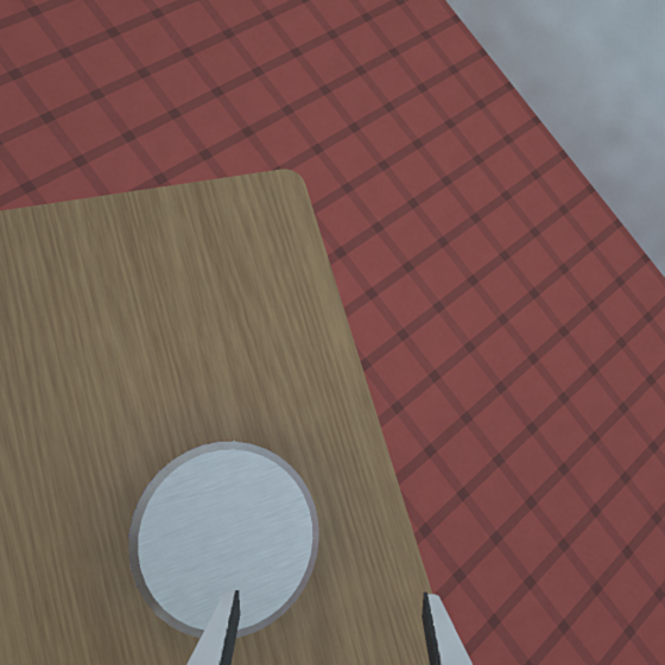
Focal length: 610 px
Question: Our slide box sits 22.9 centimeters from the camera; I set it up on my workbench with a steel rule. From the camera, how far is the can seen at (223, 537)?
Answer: 27 centimeters

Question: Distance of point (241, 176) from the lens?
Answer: 35.4 centimeters

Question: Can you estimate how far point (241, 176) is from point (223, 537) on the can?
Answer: 20.1 centimeters

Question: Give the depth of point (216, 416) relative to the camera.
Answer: 31.6 centimeters

